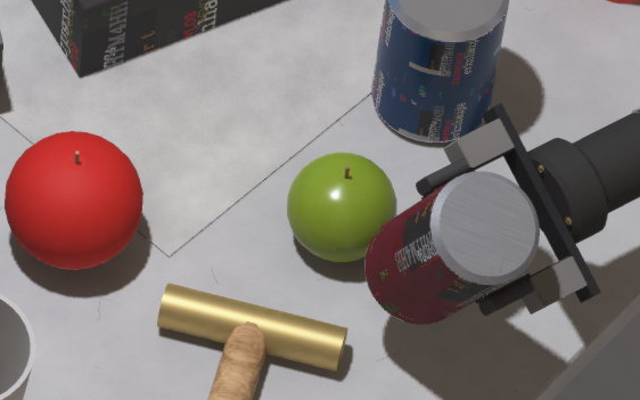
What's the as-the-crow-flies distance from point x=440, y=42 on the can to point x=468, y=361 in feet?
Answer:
0.6 ft.
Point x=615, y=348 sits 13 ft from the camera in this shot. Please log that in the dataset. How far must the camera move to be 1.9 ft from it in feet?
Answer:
11.1 ft.
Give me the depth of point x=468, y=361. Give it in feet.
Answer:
9.3 ft.
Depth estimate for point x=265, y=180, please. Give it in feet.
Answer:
9.5 ft.
